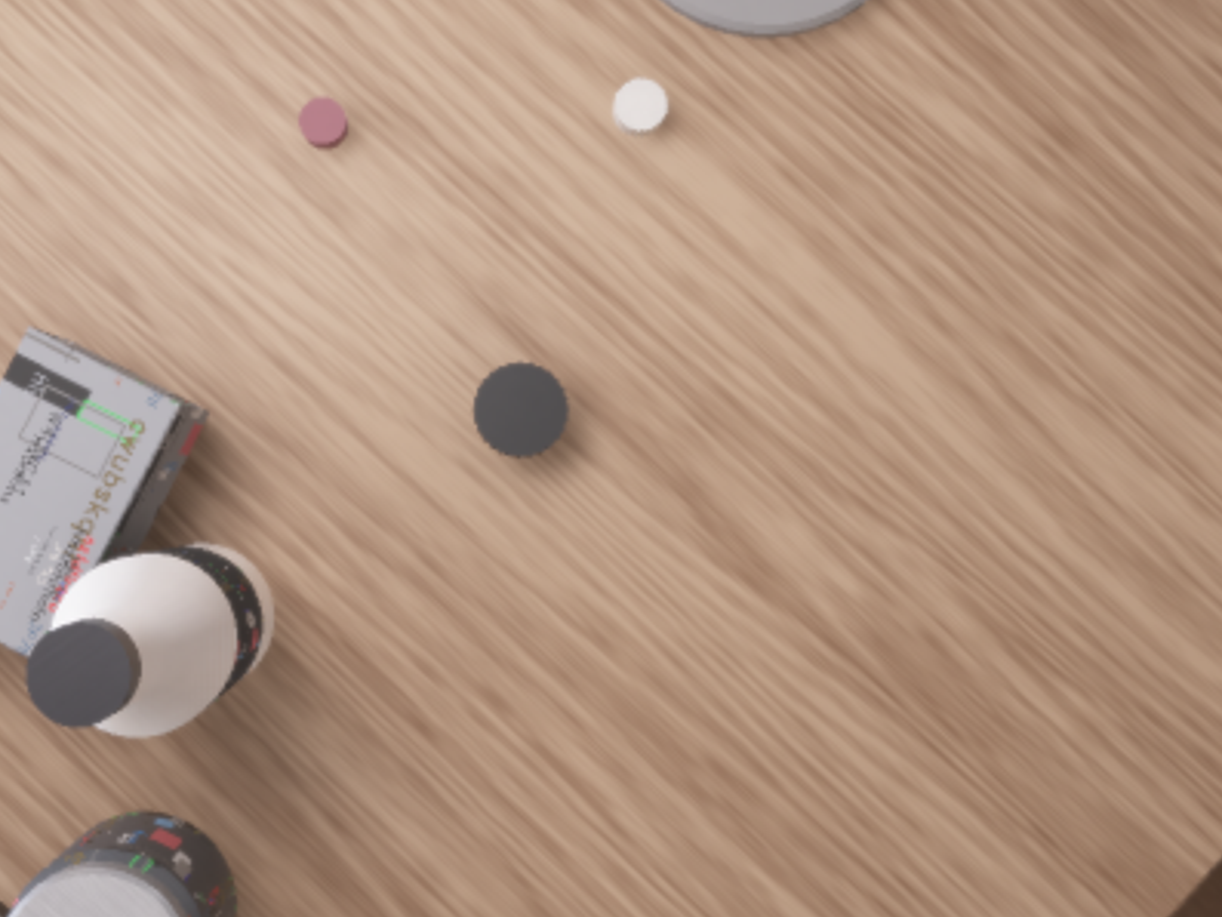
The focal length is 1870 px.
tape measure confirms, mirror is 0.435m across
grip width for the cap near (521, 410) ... 0.036m.
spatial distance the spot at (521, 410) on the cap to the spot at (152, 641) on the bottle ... 0.214m.
